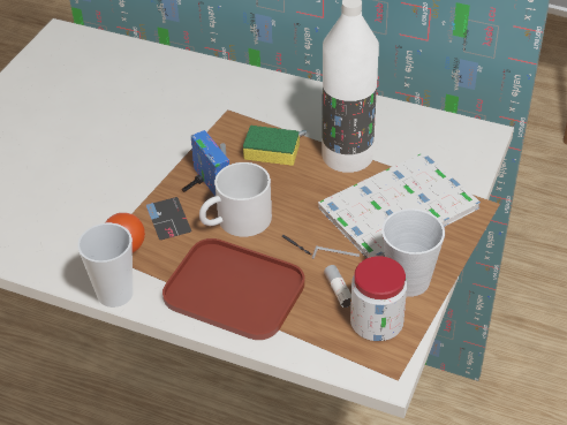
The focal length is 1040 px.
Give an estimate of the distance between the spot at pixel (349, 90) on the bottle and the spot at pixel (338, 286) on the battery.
1 ft

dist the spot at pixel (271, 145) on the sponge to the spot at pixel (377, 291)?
1.4 ft

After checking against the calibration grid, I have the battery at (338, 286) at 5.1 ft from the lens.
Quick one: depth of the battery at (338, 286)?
5.1 ft

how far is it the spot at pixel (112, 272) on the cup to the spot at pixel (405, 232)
1.4 ft

